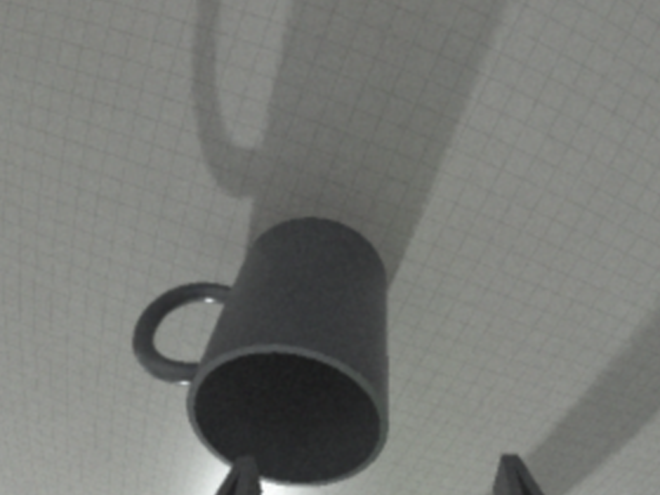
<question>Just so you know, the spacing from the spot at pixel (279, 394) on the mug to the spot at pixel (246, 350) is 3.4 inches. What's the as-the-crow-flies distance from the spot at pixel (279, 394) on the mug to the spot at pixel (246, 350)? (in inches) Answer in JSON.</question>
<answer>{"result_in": 3.4}</answer>
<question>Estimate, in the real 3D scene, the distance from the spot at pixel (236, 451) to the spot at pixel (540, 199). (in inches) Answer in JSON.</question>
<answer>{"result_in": 7.3}</answer>
